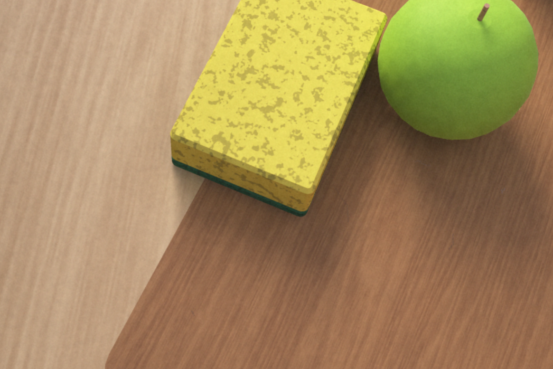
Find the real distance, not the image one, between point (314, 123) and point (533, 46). That's roughly 11 centimetres.
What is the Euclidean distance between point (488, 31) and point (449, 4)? Roughly 2.2 centimetres in a straight line.
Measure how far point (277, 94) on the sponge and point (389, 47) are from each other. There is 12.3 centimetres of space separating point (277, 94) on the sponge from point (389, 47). It comes to 12.3 centimetres.
